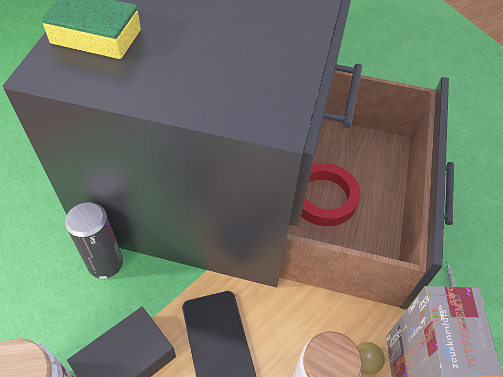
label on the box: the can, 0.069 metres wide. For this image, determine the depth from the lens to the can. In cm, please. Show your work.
Actual span ≈ 6.9 cm, as given
Edge pixels: (77, 249), (112, 231)
Span in the image = sqrt((112 - 77)^2 + (249 - 231)^2) = 39 px
Focal length ≈ 500 px
Distance = focal length * actual span / span in the image = 500 * 6.9 / 39 = 88.5 cm
